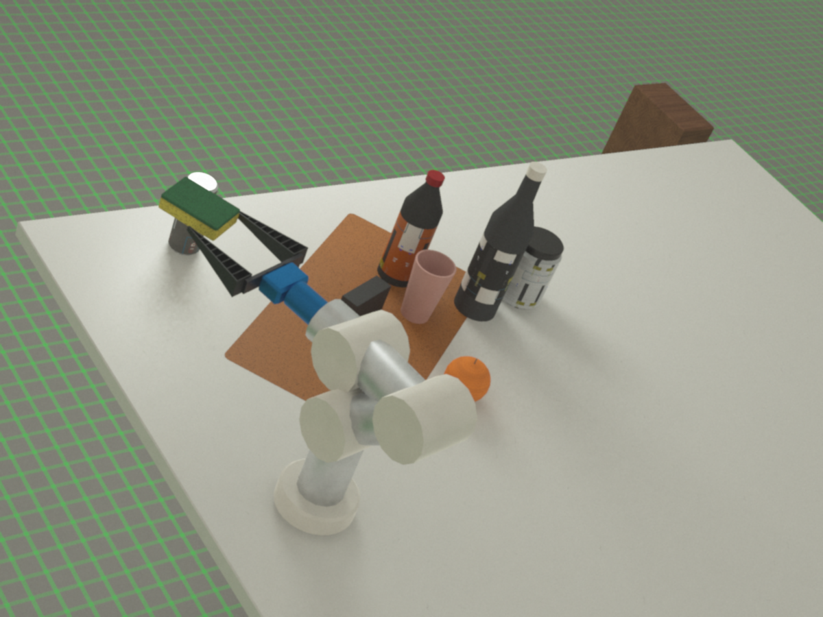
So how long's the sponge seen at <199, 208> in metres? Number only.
0.1
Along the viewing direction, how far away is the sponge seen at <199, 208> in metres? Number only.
2.03
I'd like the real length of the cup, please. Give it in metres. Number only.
0.12
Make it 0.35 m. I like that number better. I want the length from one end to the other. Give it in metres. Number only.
0.12
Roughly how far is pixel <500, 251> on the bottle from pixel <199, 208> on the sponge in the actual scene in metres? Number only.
0.57
